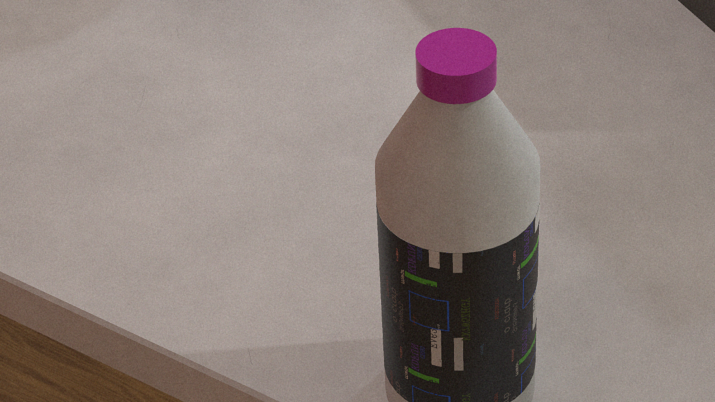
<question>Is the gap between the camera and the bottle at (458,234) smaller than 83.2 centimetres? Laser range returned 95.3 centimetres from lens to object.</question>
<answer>No.</answer>
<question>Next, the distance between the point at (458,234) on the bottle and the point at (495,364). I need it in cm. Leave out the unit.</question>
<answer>10.1</answer>
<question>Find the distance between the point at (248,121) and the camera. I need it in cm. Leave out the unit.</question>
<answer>128.5</answer>
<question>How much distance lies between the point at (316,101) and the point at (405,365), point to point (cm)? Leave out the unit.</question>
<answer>31.5</answer>
